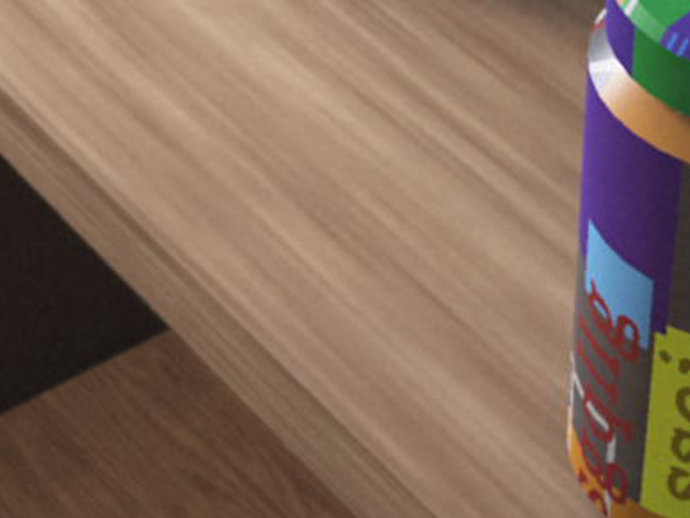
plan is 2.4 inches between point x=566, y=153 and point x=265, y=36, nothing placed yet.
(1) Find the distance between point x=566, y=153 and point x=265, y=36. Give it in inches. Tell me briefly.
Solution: About 3.4 inches, straight-line.
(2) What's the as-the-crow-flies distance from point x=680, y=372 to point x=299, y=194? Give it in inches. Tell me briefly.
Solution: Estimated: 5.7 inches.
